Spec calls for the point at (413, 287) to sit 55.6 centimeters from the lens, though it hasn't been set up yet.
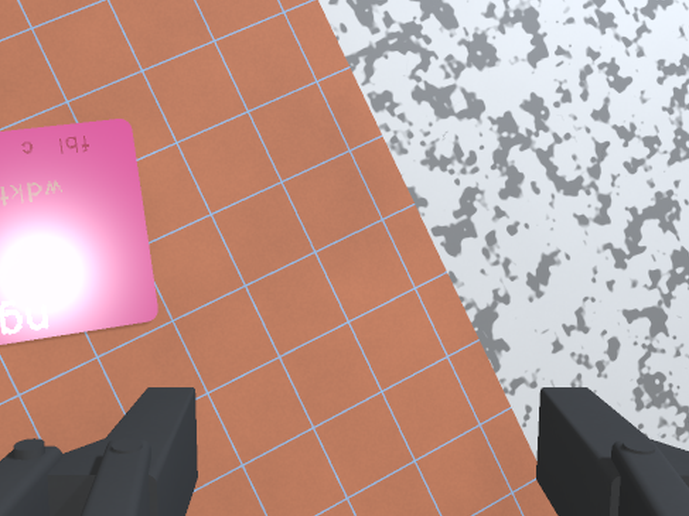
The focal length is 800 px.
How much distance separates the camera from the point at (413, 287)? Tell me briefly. The depth of the point at (413, 287) is 22.4 centimeters.
